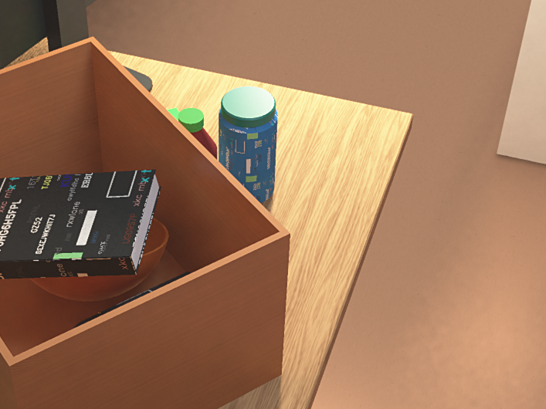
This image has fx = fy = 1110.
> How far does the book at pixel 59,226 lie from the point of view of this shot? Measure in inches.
46
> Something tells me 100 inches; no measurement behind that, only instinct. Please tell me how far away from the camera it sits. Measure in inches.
46
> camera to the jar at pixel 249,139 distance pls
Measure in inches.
52.9
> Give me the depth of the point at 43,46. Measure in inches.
65.8
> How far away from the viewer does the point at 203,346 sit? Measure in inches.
43.5
